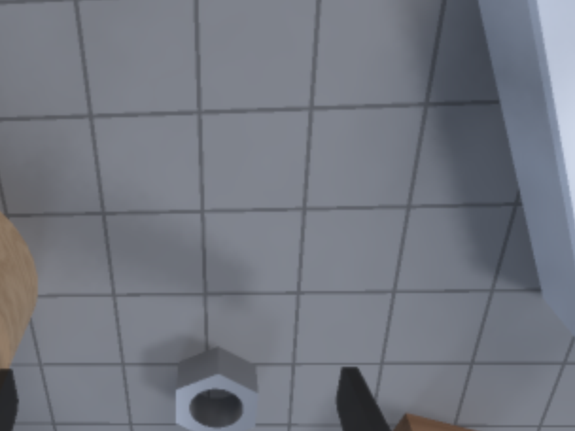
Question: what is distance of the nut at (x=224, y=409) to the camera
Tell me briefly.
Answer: Maybe 14.6 centimeters.

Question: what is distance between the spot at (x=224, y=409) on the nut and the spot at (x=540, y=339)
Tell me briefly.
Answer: 7.6 centimeters or so.

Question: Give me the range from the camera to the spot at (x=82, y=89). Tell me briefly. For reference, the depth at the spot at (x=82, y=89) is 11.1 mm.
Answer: About 11.1 centimeters, going by the photo. Is 11.1 mm a typo?

